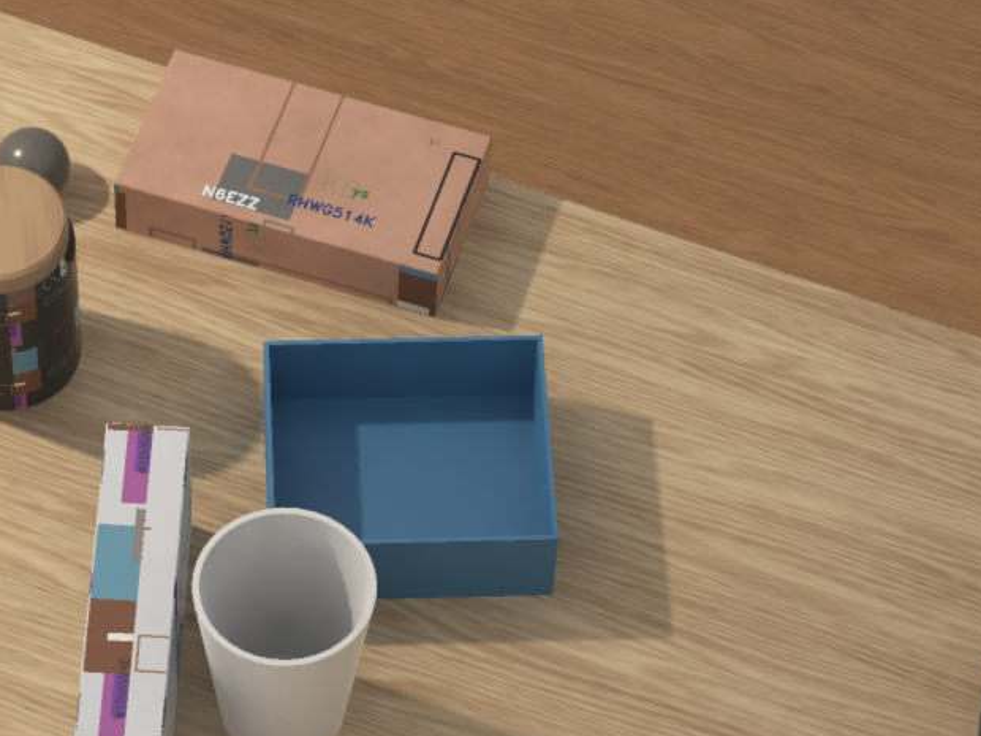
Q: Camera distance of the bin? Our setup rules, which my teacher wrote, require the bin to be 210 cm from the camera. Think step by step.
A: True size ≈ 14.0 cm
Edges: (266, 471), (551, 464)
Size in pixels = √((551 - 266)² + (471 - 464)²) = 285 px
Focal length ≈ 4270 px
Depth = focal length · true size / size in pixels = 4270 · 14.0 / 285 = 209.8 cm
